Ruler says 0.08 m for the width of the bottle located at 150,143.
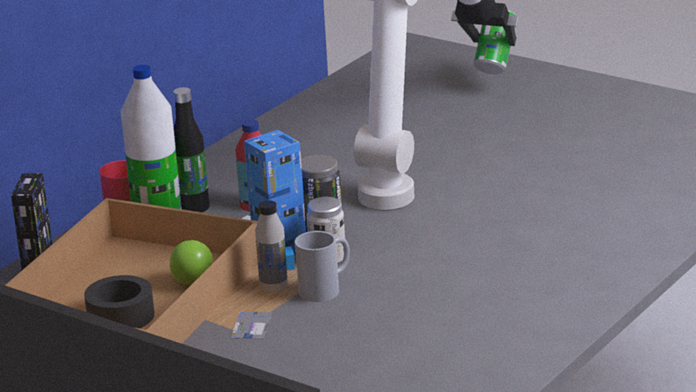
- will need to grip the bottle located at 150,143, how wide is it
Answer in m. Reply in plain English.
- Width-wise, the bottle located at 150,143 comes in at 0.08 m.
